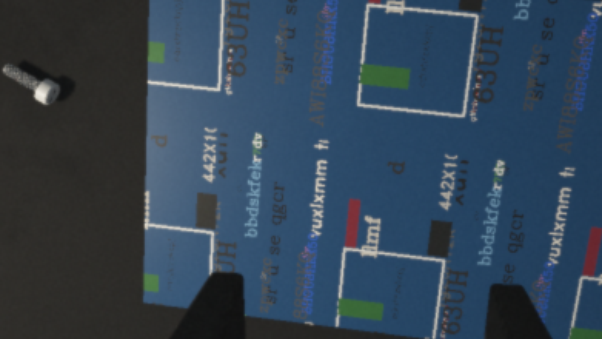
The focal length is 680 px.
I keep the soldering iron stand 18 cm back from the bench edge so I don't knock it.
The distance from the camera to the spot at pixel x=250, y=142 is 33 cm.
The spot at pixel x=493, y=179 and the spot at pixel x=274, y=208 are 10.6 cm apart.
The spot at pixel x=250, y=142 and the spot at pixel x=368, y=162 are 5.7 cm apart.
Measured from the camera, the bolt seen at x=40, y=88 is 34.2 cm away.
